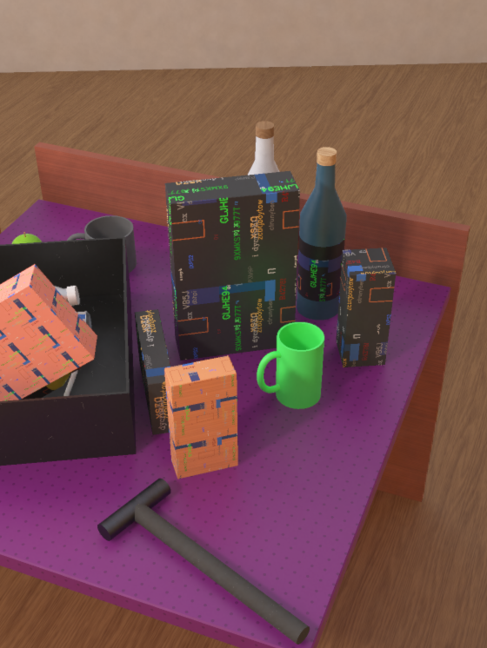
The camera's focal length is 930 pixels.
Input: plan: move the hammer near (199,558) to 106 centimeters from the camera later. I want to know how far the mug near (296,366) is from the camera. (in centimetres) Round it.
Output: 138 centimeters.
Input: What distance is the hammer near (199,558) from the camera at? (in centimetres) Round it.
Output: 118 centimeters.
